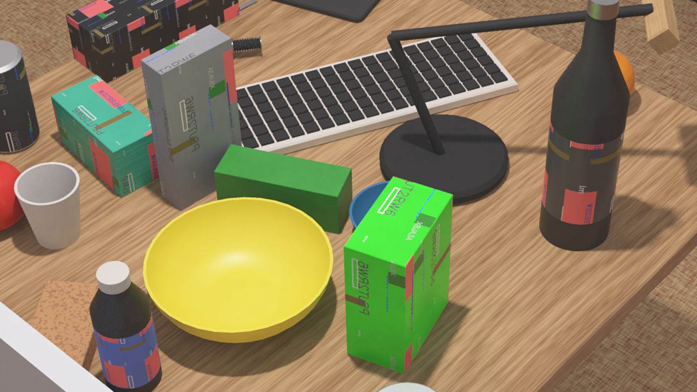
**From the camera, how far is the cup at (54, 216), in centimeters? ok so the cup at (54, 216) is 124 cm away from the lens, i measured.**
124 cm

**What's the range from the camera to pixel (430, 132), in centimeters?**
approximately 133 cm

